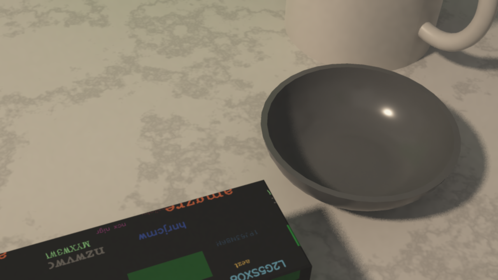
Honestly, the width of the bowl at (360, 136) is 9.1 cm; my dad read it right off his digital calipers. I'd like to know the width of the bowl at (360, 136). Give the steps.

Real size ≈ 9.1 cm (as stated)
So the width is 9.1 cm.
